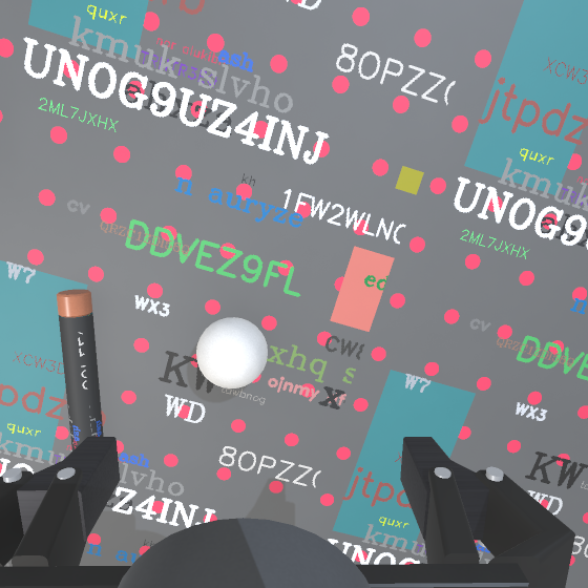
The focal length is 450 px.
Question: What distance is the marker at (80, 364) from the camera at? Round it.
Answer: Somewhere near 26cm.

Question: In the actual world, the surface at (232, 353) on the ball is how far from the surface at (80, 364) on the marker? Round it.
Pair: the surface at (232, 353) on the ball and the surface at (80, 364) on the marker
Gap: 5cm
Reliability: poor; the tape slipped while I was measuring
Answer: That's roughly 9cm.

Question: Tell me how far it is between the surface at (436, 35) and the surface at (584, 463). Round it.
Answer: Estimated: 28cm.

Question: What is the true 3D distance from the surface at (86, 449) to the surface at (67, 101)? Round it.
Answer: roughly 19cm

